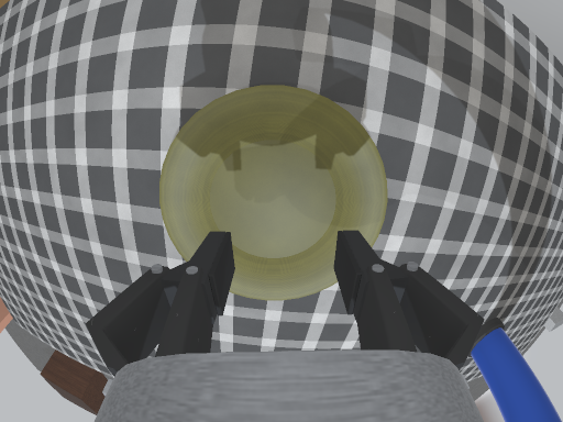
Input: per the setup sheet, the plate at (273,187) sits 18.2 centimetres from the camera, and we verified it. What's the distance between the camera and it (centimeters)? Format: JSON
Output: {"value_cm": 18.2}
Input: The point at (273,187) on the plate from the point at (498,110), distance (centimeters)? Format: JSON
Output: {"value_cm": 23.7}
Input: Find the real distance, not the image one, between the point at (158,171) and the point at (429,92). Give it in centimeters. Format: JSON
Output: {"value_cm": 23.2}
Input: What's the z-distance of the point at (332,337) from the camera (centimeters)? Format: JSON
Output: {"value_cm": 25.9}
